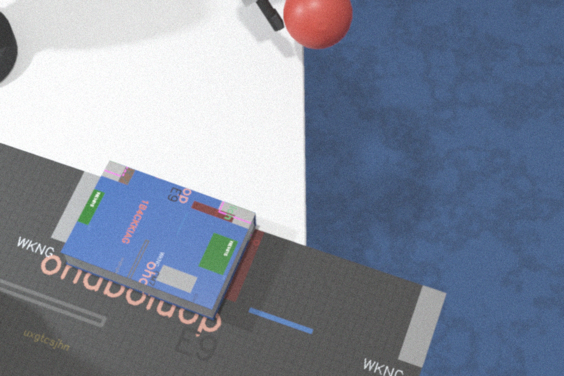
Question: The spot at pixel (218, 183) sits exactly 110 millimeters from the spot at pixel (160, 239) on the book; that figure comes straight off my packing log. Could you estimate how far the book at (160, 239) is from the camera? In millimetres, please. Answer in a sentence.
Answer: The depth is 1215 millimeters.

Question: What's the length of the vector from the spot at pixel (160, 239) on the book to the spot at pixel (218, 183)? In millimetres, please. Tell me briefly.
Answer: 110 millimeters

